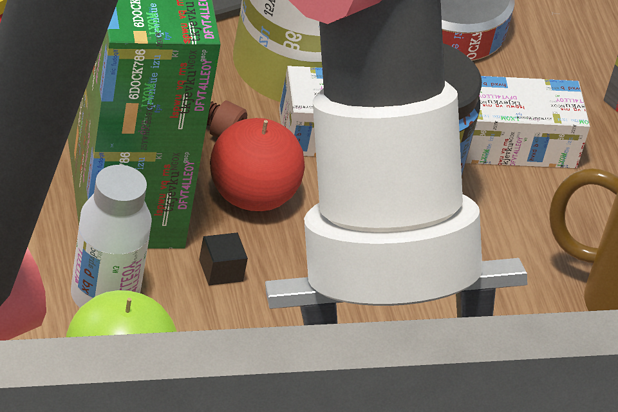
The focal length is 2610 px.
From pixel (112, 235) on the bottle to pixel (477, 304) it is 49.2 cm.
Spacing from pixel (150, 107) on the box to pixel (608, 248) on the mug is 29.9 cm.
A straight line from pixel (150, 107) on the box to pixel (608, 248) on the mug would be 29.9 cm long.
